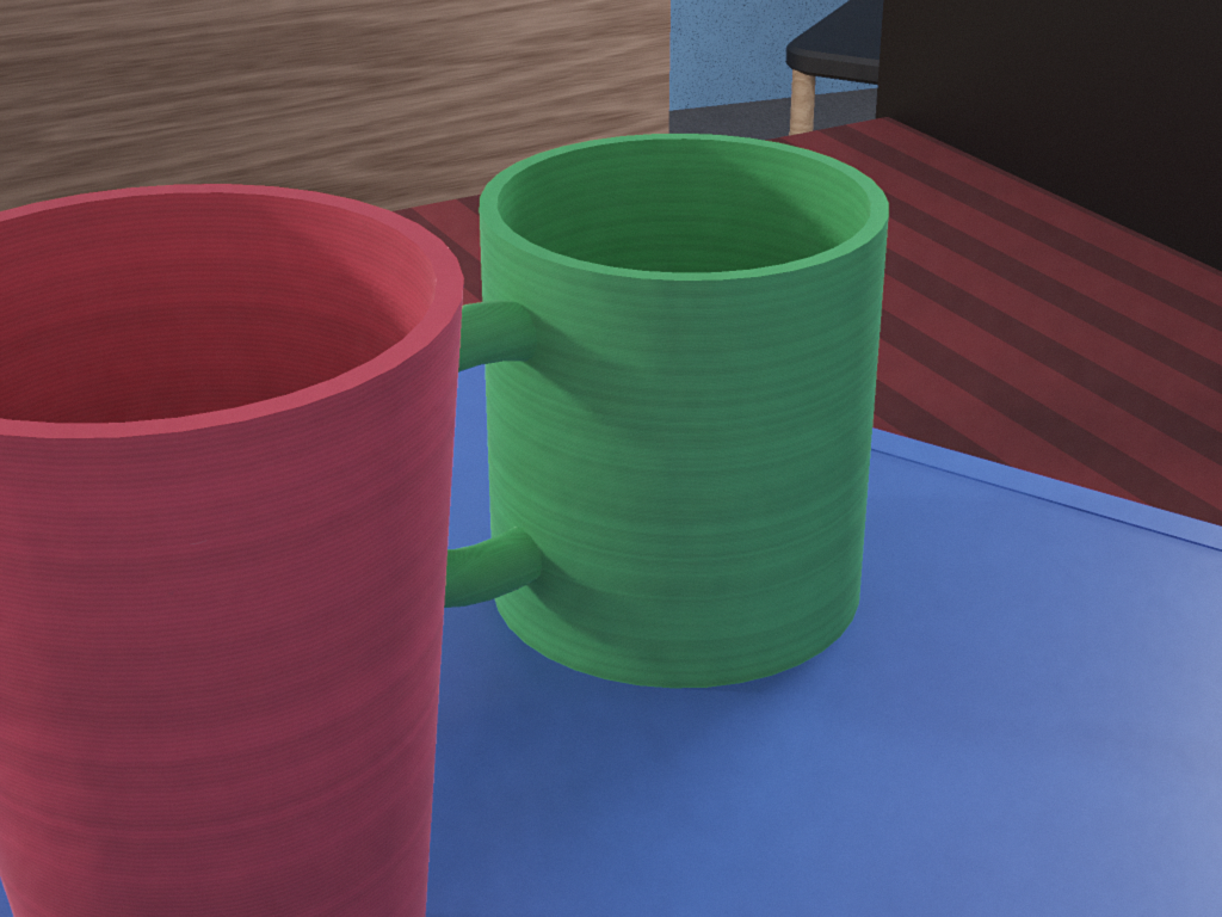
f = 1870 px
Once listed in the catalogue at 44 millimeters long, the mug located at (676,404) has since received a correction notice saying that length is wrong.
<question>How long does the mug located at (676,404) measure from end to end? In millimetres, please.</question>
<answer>102 millimeters</answer>
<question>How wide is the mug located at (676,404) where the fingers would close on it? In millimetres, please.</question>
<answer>67 millimeters</answer>
